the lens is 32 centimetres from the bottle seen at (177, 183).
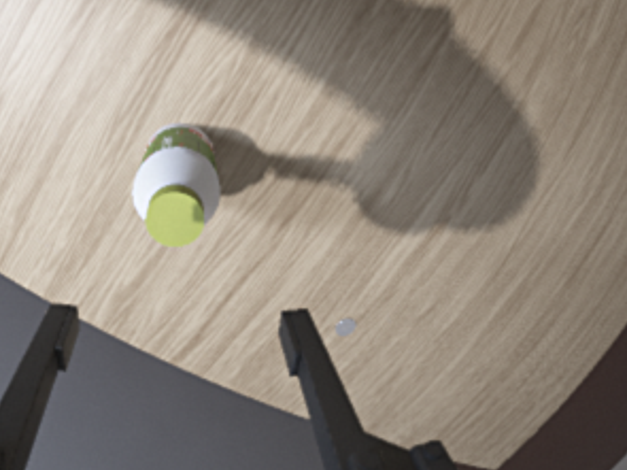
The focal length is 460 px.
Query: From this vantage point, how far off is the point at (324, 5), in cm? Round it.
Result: Relative to the camera, the point at (324, 5) sits at a depth of 43 centimetres.
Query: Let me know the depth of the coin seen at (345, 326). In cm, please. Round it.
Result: The z-distance from the camera to the coin seen at (345, 326) is 60 centimetres.
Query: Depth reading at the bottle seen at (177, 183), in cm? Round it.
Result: The distance between the lens and the bottle seen at (177, 183) is 32 centimetres.
